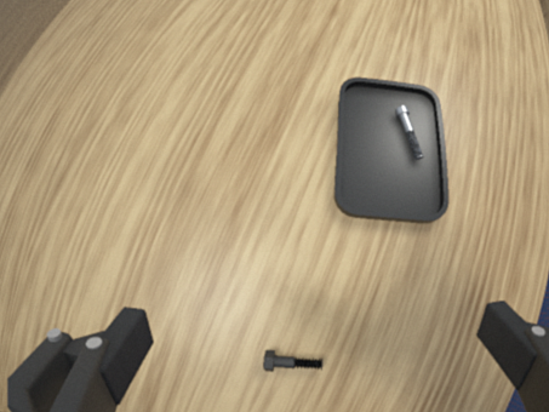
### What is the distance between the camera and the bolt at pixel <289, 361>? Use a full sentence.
The z-distance from the camera to the bolt at pixel <289, 361> is 0.212 meters.

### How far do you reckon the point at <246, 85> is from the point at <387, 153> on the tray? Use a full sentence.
The Euclidean distance from the point at <387, 153> on the tray to the point at <246, 85> measures 0.15 meters.

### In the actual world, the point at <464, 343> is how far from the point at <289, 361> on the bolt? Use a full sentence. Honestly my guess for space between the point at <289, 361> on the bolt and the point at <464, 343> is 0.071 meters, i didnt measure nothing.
A string stretched from the point at <289, 361> on the bolt to the point at <464, 343> would measure 0.148 meters.

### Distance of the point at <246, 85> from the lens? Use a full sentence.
Measured from the camera, the point at <246, 85> is 0.292 meters away.

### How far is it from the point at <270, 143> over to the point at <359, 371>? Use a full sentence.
In the real scene, the point at <270, 143> and the point at <359, 371> are separated by 0.206 meters, point to point.

